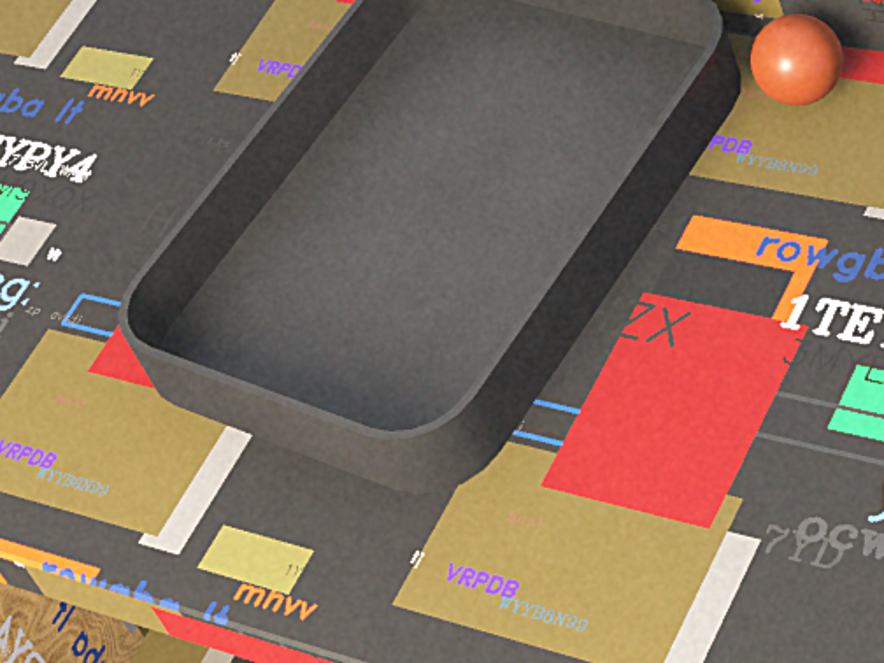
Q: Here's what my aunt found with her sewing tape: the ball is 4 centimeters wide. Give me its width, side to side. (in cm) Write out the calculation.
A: Physical span = 4.0 cm (from the question)
So the width is 4.0 cm.
